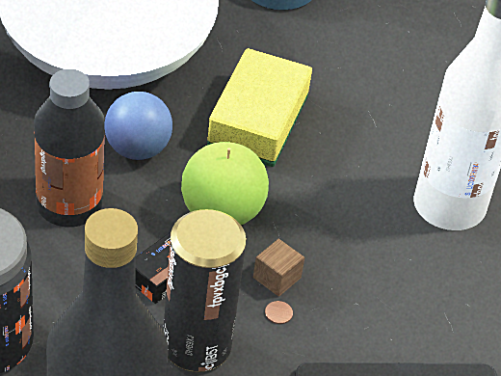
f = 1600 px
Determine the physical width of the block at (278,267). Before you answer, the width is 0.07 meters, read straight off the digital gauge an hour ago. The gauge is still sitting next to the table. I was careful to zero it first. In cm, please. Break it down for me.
Actual size: about 7.0 cm (given)
No estimate is needed, so the answer is 7.0 cm.
